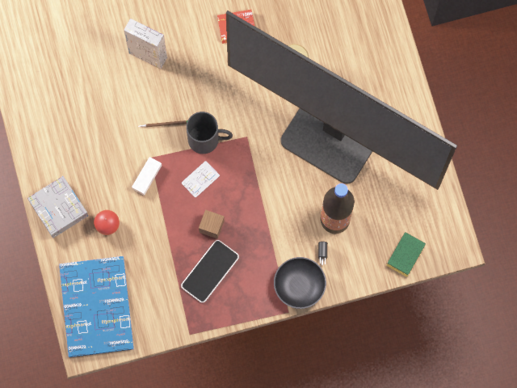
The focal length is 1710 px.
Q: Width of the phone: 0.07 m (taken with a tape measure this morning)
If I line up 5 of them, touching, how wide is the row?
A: 0.35 m.
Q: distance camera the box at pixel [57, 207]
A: 4.21 m.
